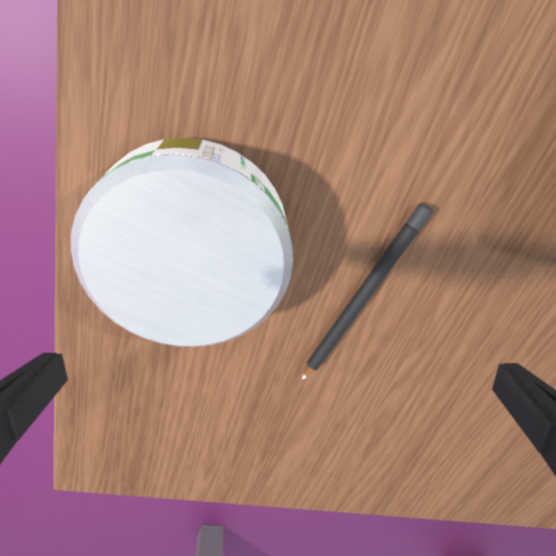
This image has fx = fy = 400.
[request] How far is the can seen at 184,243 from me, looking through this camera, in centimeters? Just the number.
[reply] 14.7
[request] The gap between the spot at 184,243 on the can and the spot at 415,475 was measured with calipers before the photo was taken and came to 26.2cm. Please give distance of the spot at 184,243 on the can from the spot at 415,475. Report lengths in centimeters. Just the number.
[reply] 26.2
